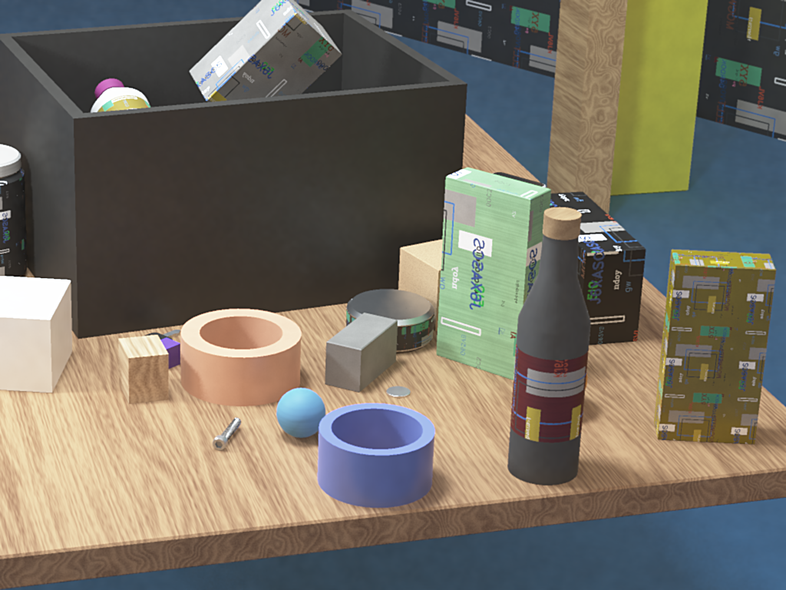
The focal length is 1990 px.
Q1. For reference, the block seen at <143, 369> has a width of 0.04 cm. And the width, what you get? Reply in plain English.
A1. About 0.04 m, going by the photo. Is 0.04 cm a typo?

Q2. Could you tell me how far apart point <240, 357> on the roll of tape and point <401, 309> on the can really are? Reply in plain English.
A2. They're about 0.21 m apart.

